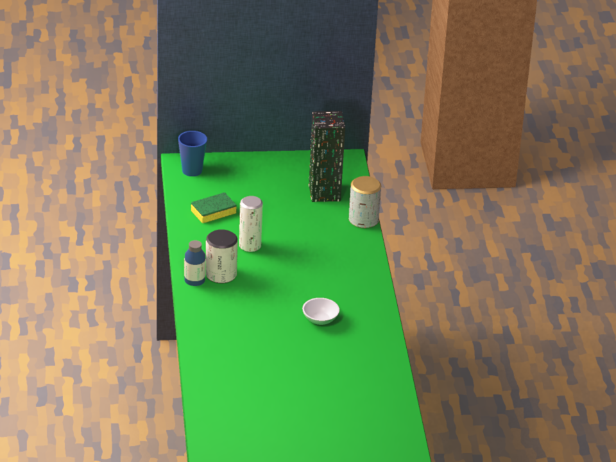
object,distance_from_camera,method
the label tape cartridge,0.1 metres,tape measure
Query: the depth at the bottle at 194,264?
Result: 5.35 metres.
